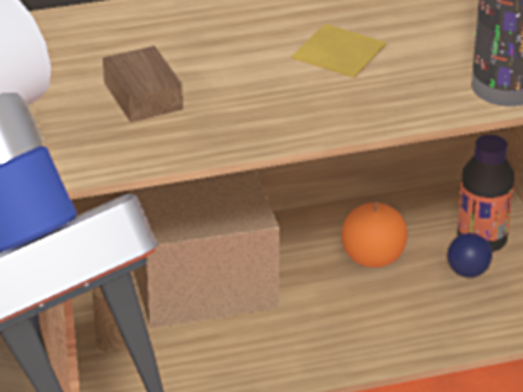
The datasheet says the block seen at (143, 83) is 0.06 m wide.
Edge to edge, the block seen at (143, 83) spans 0.06 m.
